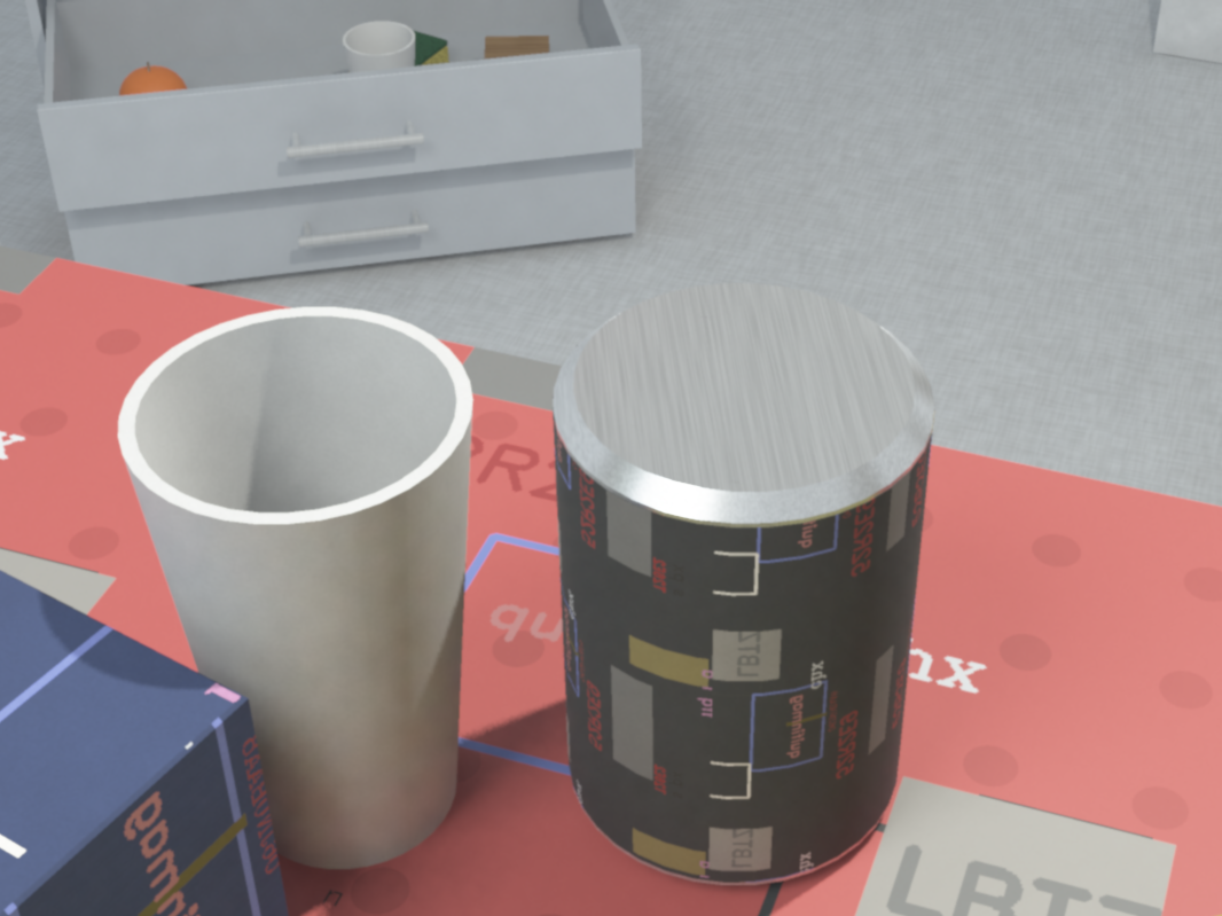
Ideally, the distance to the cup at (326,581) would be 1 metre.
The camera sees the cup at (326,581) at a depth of 0.387 metres.
